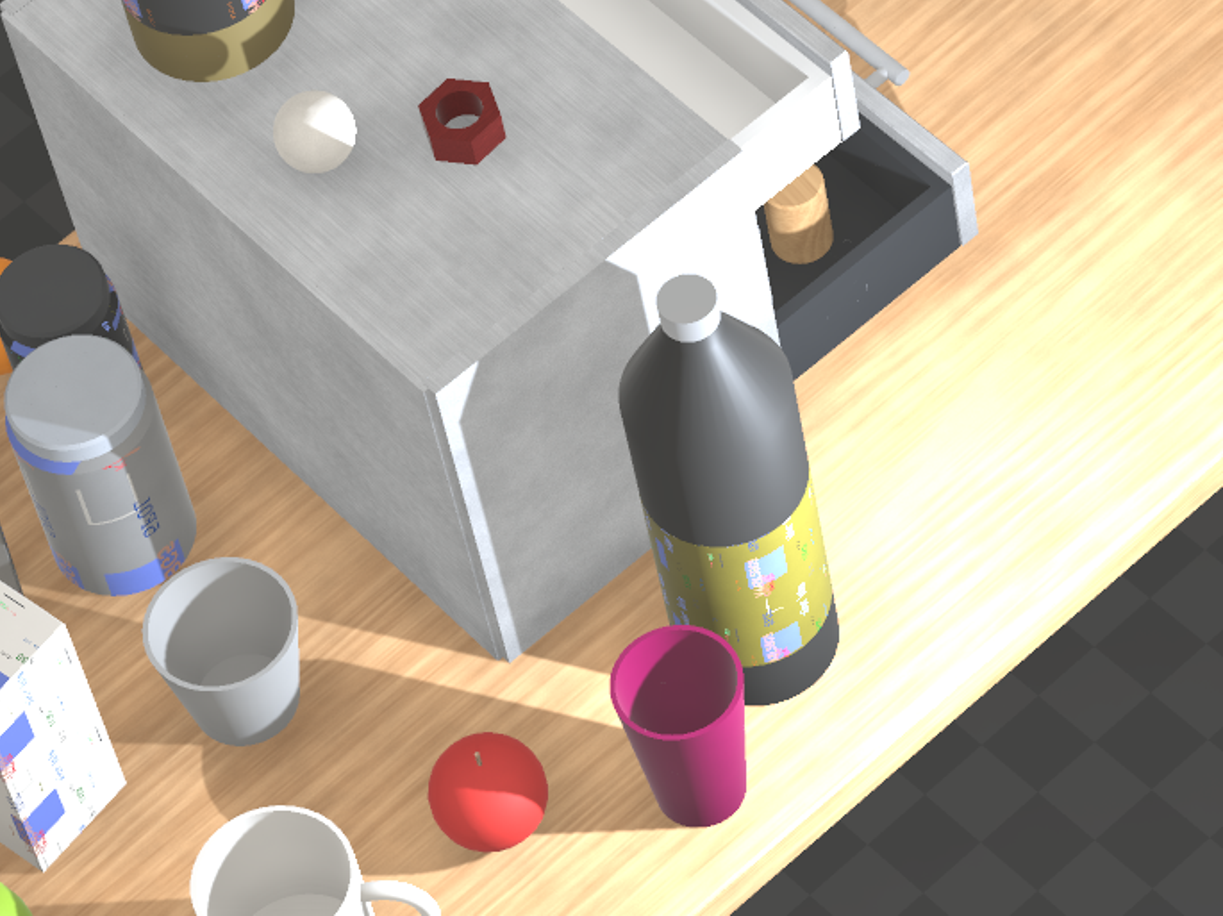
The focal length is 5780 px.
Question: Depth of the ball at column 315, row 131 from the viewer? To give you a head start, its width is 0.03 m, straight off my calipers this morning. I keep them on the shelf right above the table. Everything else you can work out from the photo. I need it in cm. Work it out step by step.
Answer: Physical size = 3.0 cm, as given
Opposite edges: (274, 132), (354, 132)
Apparent size = 354 - 274 = 80 px
Depth = focal length * physical size / apparent size = 5780 * 3.0 / 80 = 216.8 cm
